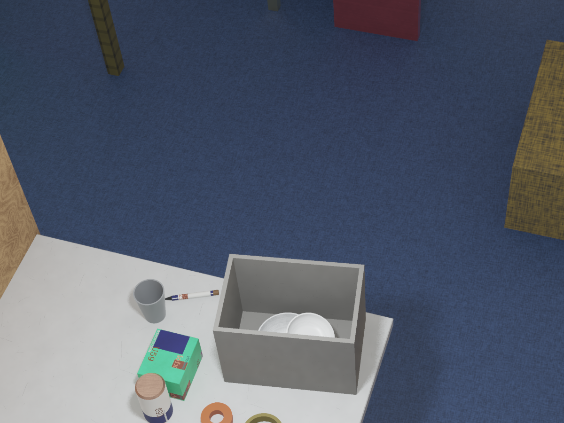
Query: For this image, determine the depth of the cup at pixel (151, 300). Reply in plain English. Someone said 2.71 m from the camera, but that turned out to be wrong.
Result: The cup at pixel (151, 300) sits 2.69 m from the camera.
